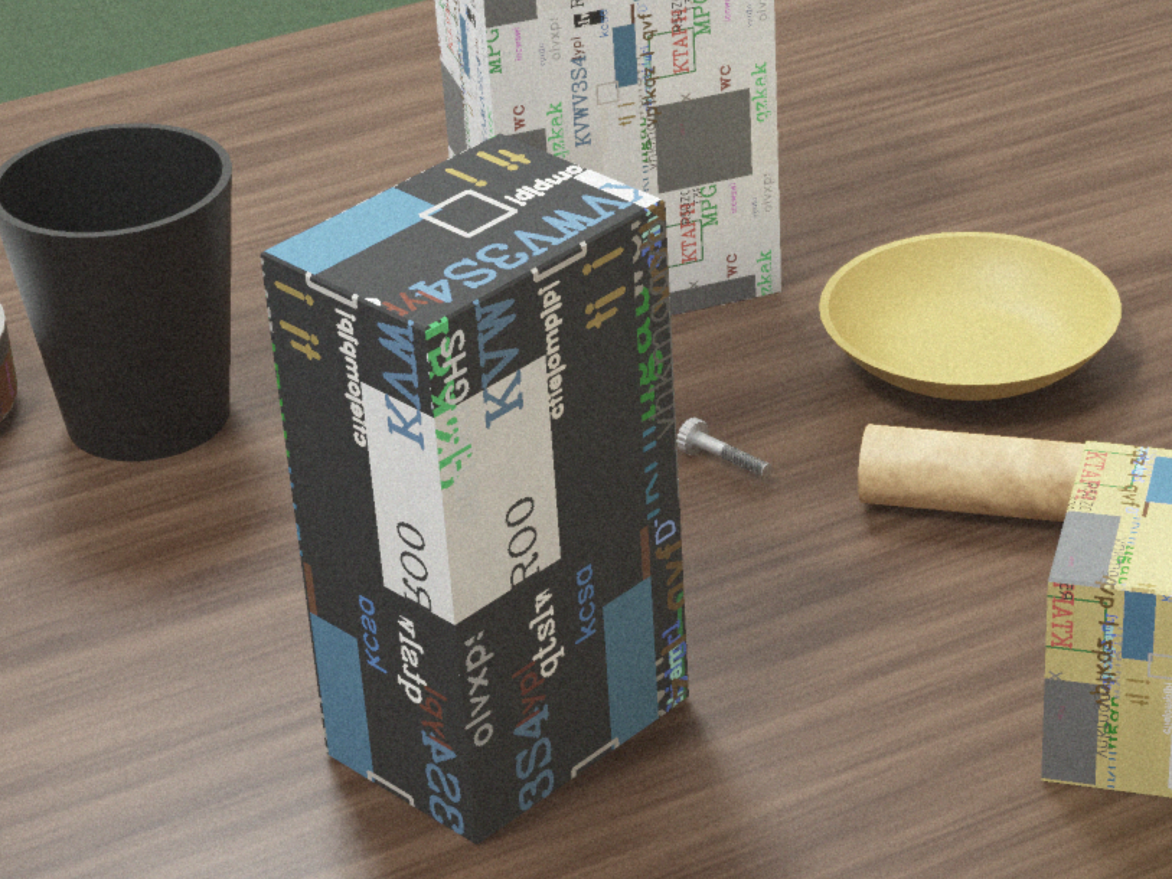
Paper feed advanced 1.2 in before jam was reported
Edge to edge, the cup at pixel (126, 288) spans 2.6 in.
